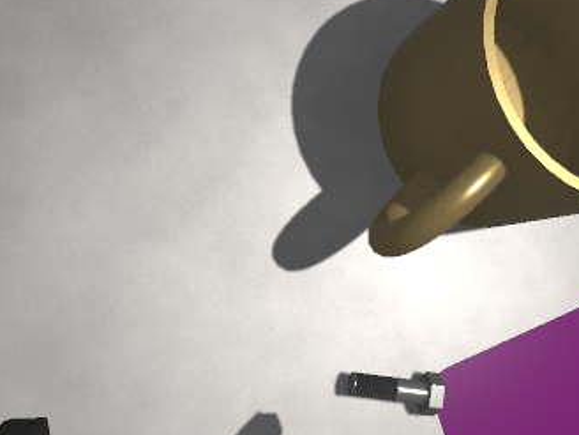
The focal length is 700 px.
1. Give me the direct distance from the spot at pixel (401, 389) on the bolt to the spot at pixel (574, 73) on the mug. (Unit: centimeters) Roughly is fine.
14
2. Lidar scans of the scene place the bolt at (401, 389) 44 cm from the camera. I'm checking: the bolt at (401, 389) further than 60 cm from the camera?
no
